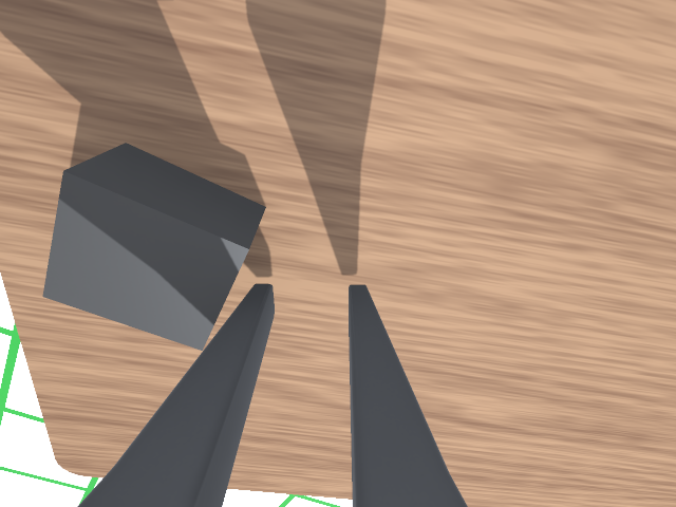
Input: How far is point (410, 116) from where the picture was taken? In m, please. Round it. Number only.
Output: 0.1
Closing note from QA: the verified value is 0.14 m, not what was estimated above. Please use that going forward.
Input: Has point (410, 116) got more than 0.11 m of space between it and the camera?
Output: Yes.
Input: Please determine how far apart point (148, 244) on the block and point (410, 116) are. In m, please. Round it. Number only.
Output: 0.11
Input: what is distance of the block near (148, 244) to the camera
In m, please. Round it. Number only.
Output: 0.12
